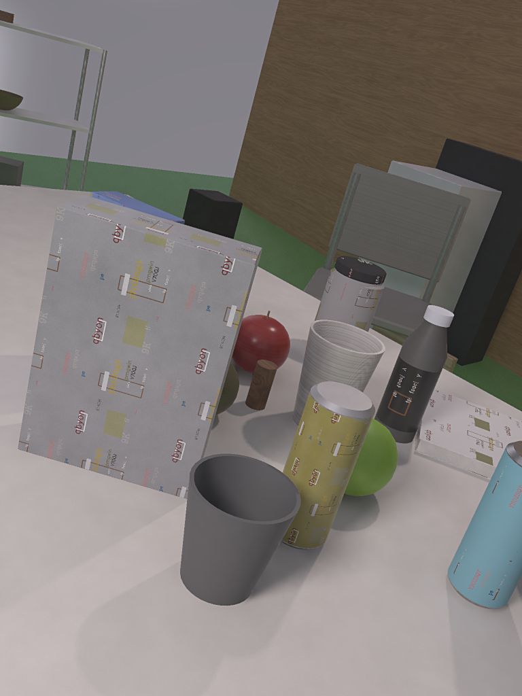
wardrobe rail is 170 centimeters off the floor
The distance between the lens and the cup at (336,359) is 70.8 centimeters.
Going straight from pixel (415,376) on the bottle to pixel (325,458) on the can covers 26.9 centimeters.
